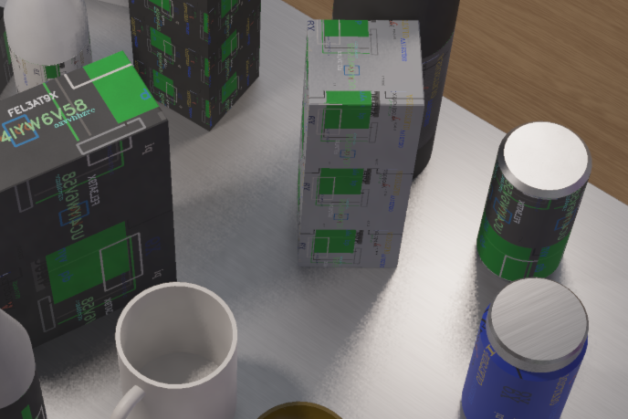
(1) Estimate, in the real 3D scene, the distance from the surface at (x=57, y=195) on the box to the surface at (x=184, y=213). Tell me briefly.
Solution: 21.5 centimetres or so.
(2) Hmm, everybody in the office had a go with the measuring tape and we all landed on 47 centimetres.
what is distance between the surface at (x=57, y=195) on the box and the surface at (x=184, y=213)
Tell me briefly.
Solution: Straight line: 47 centimetres.
